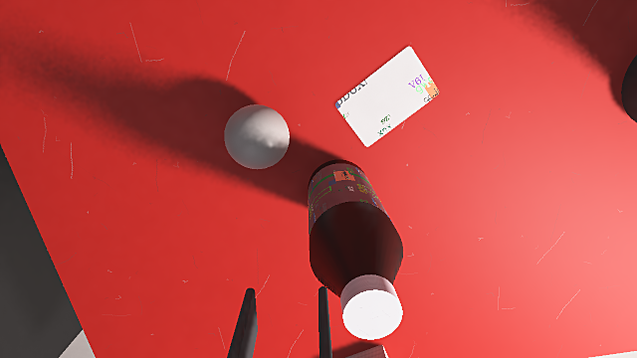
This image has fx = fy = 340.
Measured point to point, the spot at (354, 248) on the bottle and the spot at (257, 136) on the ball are 12.8 centimeters apart.
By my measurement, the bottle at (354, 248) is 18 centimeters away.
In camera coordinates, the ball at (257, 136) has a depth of 25.1 centimeters.
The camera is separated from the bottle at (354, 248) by 18 centimeters.
